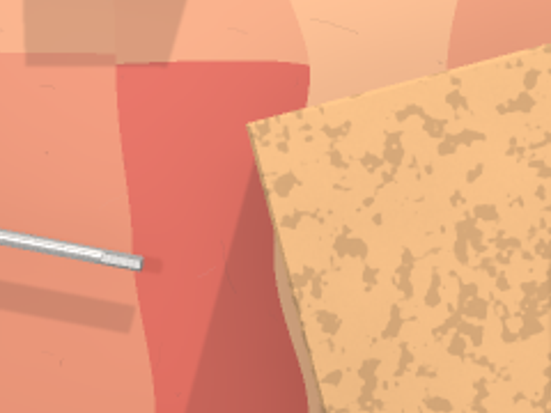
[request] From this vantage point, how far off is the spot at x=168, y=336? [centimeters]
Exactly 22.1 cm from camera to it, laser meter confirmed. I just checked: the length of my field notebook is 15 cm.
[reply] It's 22.1 cm away.
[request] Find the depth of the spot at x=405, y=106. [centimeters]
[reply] Depth: 15.5 cm.
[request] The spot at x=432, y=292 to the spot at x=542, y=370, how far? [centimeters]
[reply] It comes to 2.7 cm.
